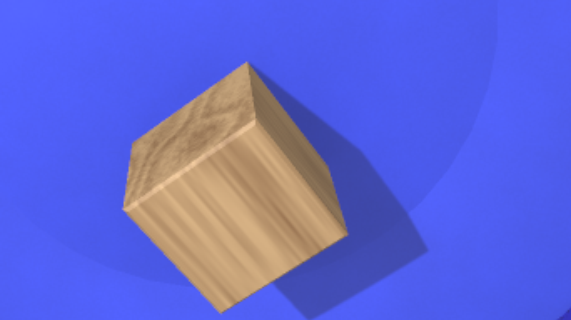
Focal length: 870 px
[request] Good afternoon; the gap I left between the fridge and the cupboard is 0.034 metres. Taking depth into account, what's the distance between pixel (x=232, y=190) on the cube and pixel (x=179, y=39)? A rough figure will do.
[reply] About 0.05 metres.
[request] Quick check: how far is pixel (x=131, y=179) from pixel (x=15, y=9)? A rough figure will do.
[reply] That's roughly 0.05 metres.
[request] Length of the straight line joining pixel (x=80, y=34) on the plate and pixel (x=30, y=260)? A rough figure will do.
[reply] Just about 0.07 metres.
